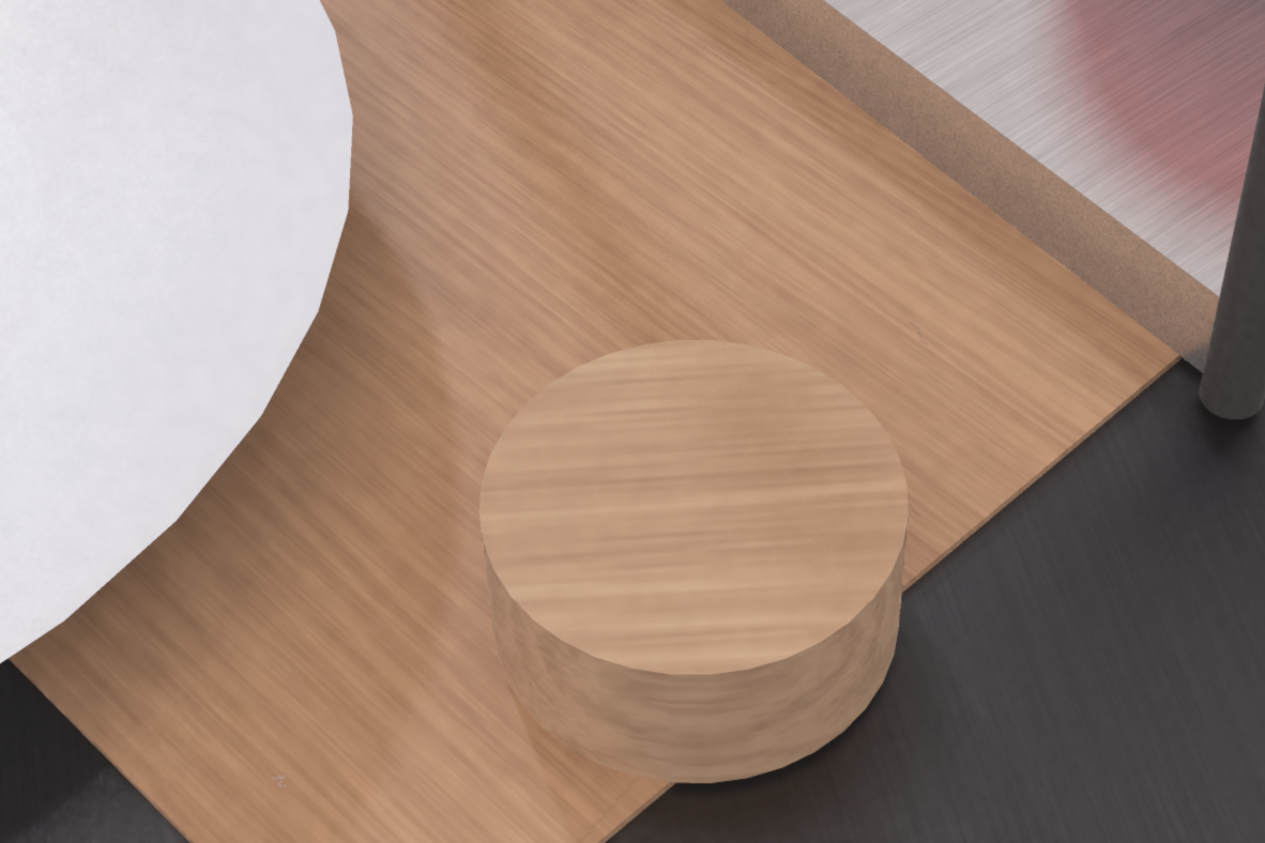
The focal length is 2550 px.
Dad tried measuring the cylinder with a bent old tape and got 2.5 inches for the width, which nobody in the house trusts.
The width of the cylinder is 1.9 inches.
